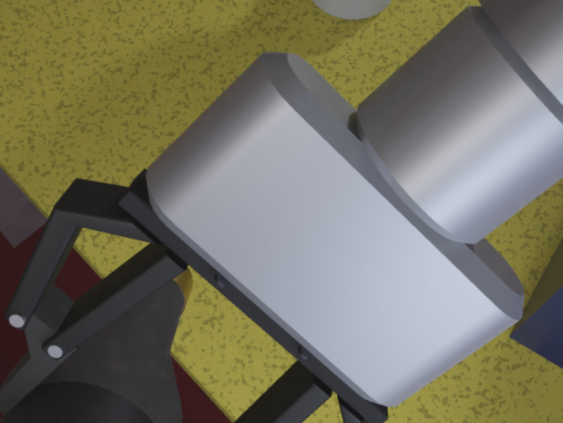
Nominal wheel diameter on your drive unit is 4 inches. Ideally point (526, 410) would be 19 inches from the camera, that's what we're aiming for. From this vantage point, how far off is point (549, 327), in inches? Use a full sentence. Seen from the camera, point (549, 327) lies at a depth of 22.6 inches.
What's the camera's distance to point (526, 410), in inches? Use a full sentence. In camera coordinates, point (526, 410) has a depth of 23.8 inches.
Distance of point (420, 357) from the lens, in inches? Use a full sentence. The camera is separated from point (420, 357) by 9.4 inches.
